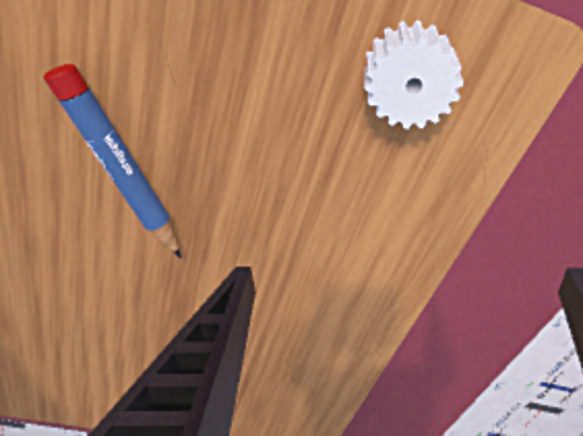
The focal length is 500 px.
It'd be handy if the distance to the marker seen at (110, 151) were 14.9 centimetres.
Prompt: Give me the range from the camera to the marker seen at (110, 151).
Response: 29.4 centimetres.

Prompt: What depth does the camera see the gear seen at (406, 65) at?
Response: 23.1 centimetres.

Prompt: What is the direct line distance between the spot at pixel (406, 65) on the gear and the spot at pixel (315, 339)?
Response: 25 centimetres.

